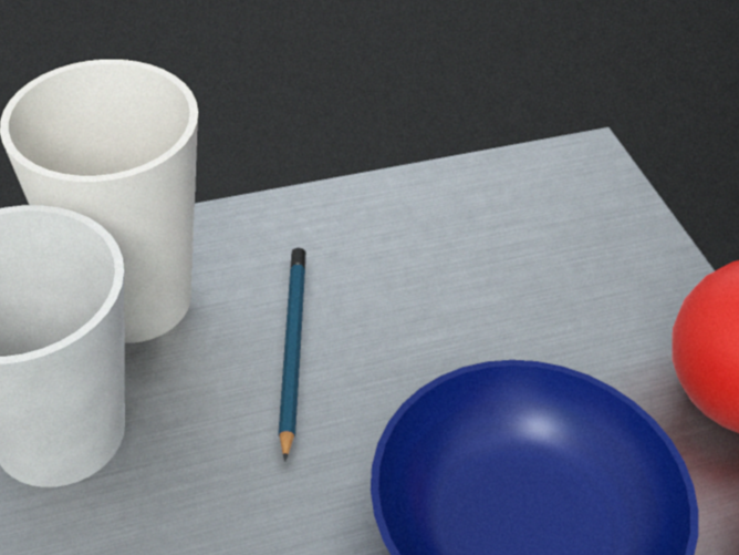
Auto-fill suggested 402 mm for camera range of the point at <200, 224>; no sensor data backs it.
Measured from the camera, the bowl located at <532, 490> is 417 mm away.
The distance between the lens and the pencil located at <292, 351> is 457 mm.
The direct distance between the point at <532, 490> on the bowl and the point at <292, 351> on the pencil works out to 117 mm.
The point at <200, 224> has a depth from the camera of 517 mm.
